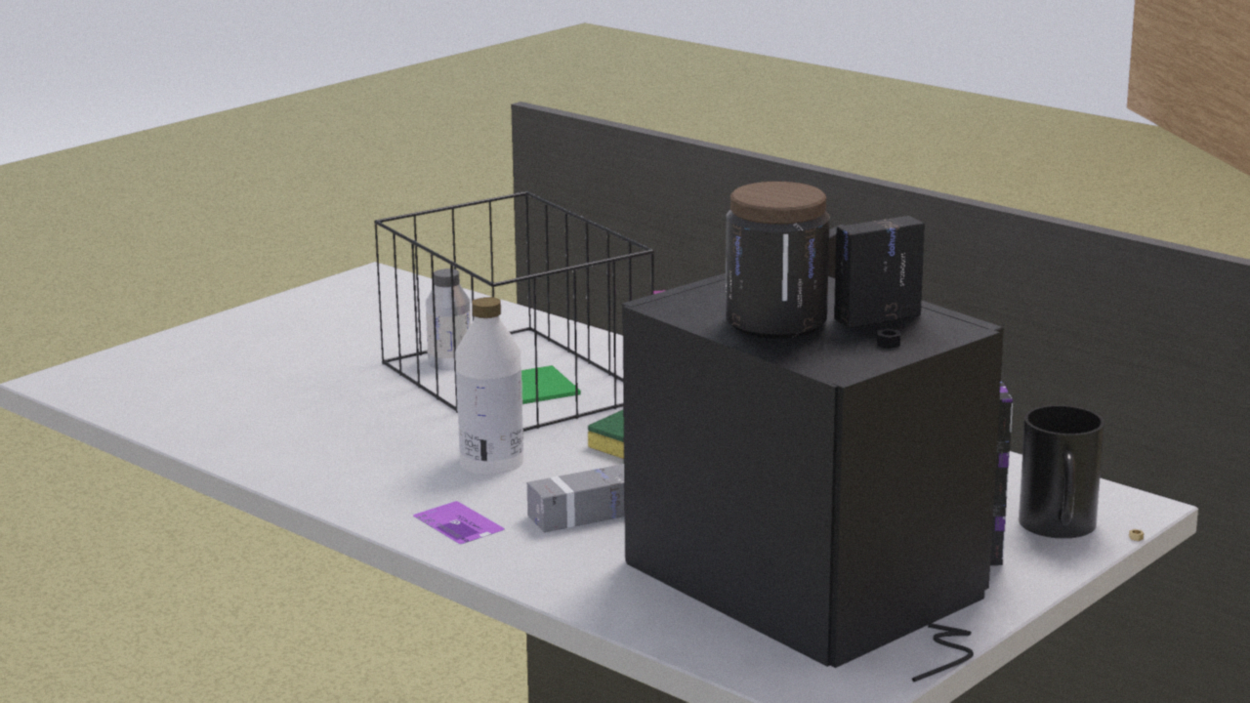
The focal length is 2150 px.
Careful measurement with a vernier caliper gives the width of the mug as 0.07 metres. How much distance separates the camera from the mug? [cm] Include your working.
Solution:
True span ≈ 7.0 cm (from the question)
Endpoints: (1021, 468), (1099, 474)
Apparent span = √((1099 − 1021)² + (474 − 468)²) = 78 px
Depth = focal length × true span ÷ apparent span = 2150 × 7.0 ÷ 78 = 192.9 cm
